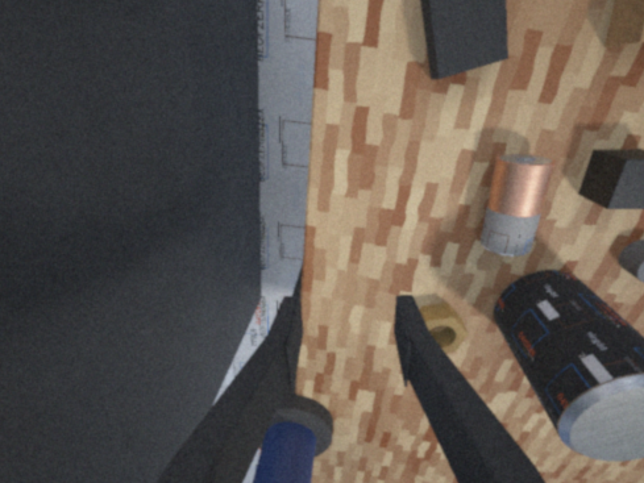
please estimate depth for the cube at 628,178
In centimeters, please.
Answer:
Close to 17.7 centimetres.
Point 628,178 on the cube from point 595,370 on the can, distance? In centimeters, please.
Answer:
I get 11.4 centimetres.
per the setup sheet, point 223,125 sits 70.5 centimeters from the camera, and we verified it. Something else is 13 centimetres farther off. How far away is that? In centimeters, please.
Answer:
That comes to 83.5 centimetres.
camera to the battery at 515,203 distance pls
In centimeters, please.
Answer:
The depth is 19.1 centimetres.
